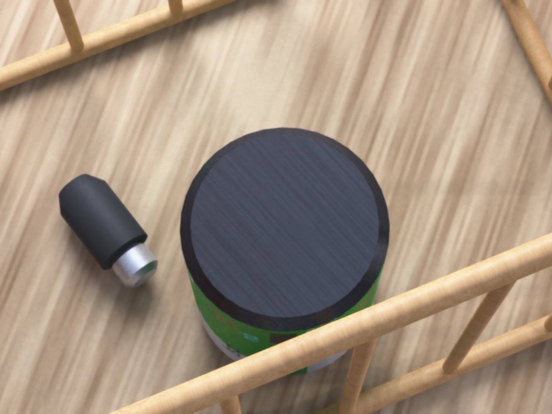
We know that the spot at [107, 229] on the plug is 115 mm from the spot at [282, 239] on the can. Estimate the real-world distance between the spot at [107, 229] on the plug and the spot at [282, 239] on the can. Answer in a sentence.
A string stretched from the spot at [107, 229] on the plug to the spot at [282, 239] on the can would measure 115 mm.

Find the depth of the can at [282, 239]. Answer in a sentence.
The camera is separated from the can at [282, 239] by 549 mm.

